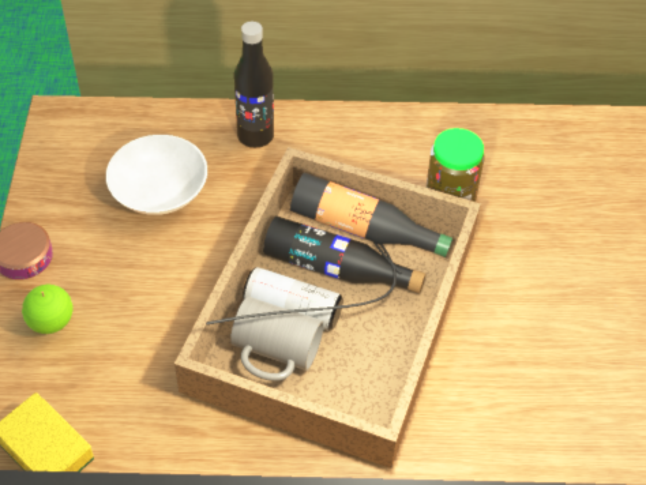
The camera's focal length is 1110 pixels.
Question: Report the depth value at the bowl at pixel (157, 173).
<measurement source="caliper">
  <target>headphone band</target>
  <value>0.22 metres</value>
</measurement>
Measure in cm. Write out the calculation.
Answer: True span ≈ 15.1 cm
Edges: (106, 175), (206, 175)
Apparent span = 206 − 106 = 100 px
Distance = focal length × true span ÷ apparent span = 1110 × 15.1 ÷ 100 = 167.6 cm
